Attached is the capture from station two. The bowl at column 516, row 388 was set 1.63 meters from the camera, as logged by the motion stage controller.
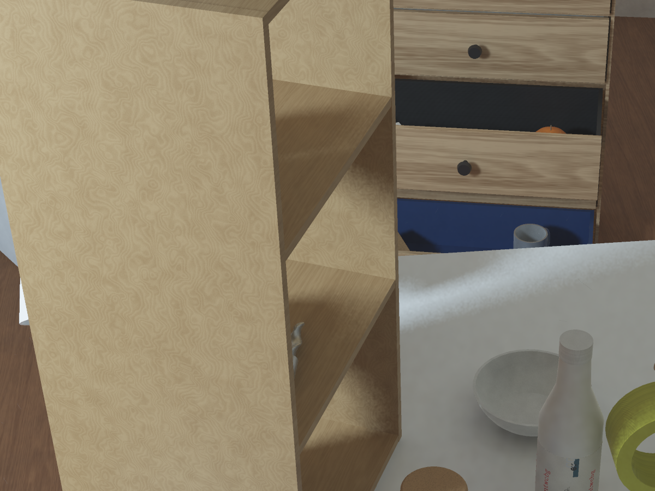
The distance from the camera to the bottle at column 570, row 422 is 1.37 meters.
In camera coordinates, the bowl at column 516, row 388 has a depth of 1.63 meters.
